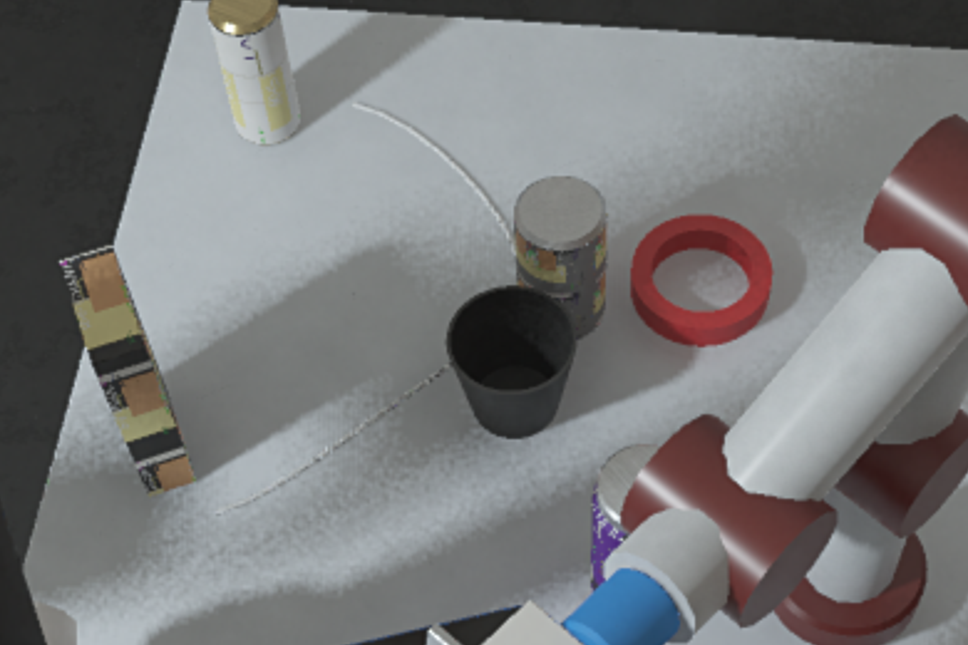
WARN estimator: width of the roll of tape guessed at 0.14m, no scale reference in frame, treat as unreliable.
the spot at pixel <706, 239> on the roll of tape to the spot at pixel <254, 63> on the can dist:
0.37m
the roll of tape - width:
0.1m
